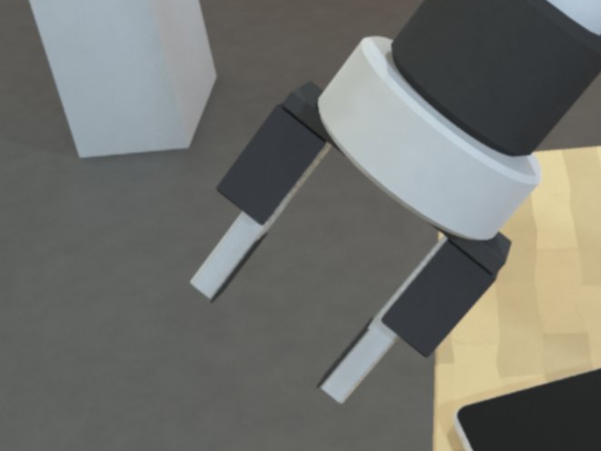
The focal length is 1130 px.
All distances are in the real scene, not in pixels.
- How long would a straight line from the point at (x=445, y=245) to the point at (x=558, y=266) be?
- 403 mm
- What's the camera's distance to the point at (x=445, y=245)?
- 355 mm
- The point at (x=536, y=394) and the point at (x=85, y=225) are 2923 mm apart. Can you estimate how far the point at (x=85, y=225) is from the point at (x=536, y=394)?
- 2923 mm
